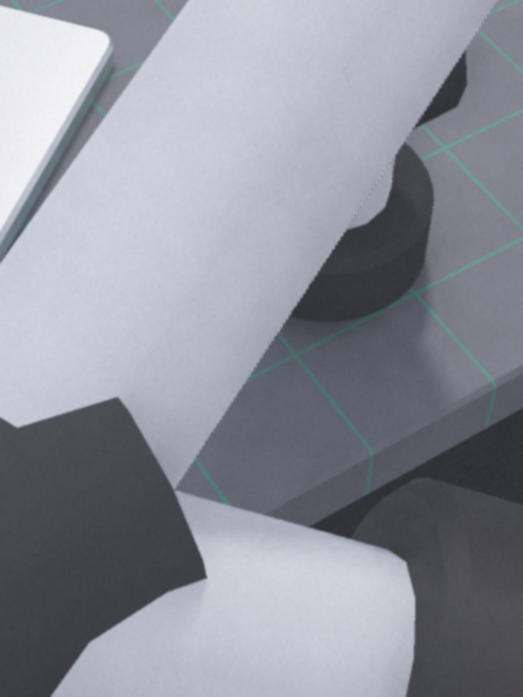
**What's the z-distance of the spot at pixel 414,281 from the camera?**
0.572 metres or so.

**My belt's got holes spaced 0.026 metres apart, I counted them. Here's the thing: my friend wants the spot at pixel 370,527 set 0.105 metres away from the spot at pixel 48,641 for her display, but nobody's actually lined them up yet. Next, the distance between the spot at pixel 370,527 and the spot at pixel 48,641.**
roughly 0.074 metres

